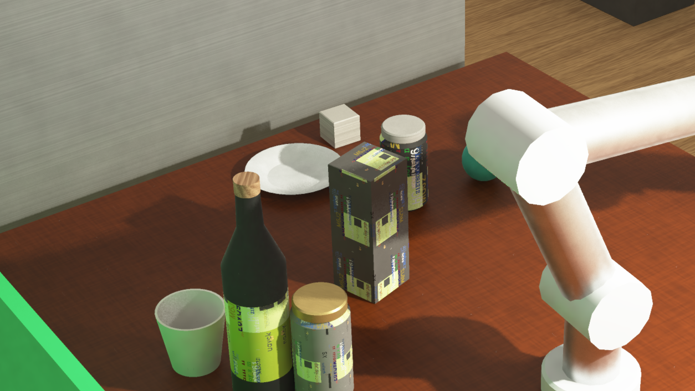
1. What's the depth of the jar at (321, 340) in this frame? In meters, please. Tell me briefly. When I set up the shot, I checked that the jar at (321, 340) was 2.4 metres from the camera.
It's 2.4 metres.
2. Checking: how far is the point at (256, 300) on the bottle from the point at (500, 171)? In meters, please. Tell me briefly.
I get 0.46 metres.
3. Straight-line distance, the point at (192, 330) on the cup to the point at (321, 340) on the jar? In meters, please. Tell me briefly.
I get 0.23 metres.
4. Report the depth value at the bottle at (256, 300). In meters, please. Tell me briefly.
It's 2.37 metres away.
